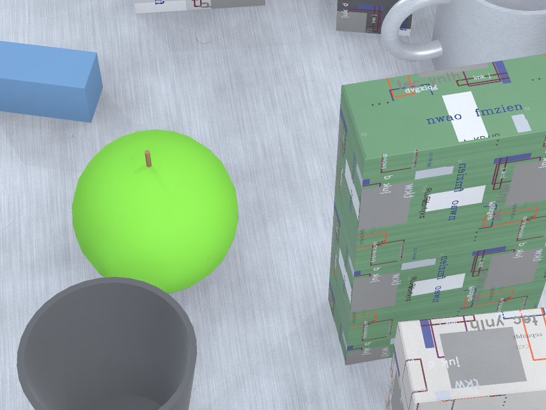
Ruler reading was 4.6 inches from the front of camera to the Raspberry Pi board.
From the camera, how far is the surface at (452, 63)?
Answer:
Around 27.7 inches.
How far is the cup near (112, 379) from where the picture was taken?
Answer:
Around 23.1 inches.
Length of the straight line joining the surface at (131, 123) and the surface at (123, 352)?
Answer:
Around 7 inches.
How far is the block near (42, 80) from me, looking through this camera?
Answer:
Around 26.9 inches.
